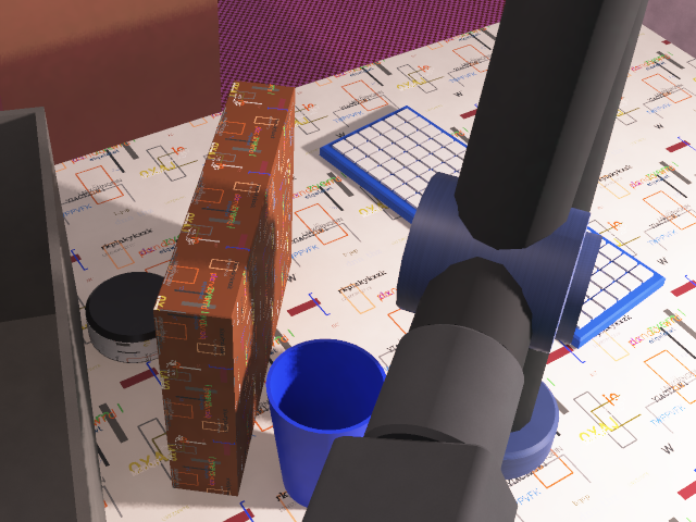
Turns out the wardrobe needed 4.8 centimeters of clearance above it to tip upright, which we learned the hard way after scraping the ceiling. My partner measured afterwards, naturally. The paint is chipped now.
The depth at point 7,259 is 87.1 centimeters.
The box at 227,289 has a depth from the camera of 68.3 centimeters.
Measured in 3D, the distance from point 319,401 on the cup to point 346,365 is 4.5 centimeters.
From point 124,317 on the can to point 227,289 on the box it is 23.4 centimeters.
